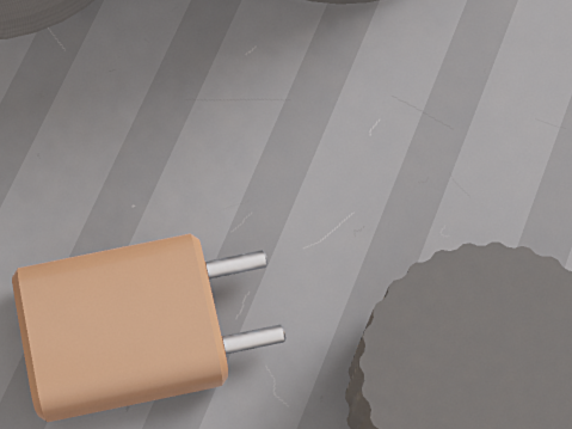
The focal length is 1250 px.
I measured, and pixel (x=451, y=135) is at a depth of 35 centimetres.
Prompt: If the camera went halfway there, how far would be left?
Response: 17.5 centimetres

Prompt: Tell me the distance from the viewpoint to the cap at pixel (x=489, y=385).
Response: 29 centimetres

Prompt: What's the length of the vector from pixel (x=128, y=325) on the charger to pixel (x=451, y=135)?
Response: 10.6 centimetres

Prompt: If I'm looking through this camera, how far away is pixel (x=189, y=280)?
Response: 31.3 centimetres

